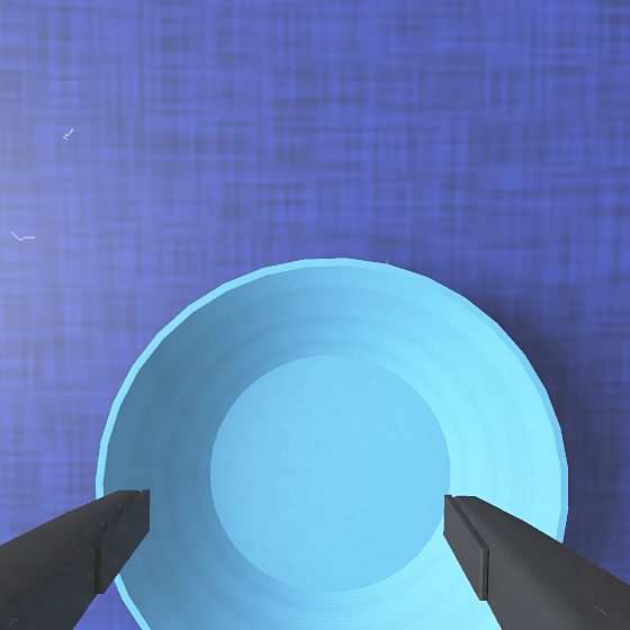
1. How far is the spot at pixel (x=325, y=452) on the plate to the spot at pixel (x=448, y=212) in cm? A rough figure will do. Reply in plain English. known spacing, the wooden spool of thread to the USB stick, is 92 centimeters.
The straight-line distance between the spot at pixel (x=325, y=452) on the plate and the spot at pixel (x=448, y=212) is 12 centimeters.
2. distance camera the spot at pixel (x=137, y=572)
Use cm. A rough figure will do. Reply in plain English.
The distance between the lens and the spot at pixel (x=137, y=572) is 18 centimeters.
